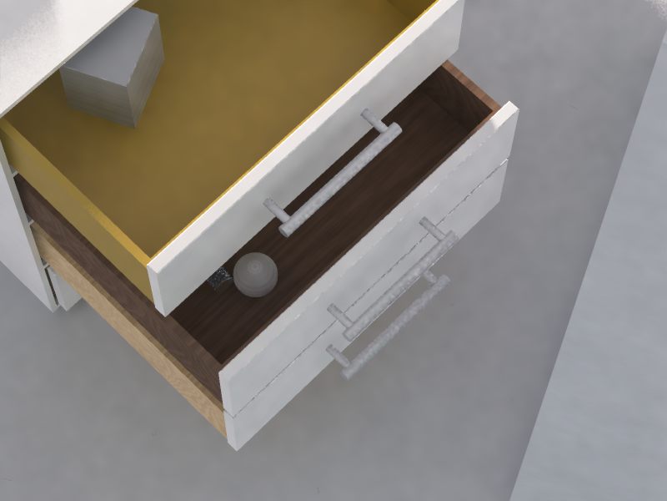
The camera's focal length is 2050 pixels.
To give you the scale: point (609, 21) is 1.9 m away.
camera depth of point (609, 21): 1.9 m.
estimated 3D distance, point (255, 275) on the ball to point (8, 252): 0.3 m.
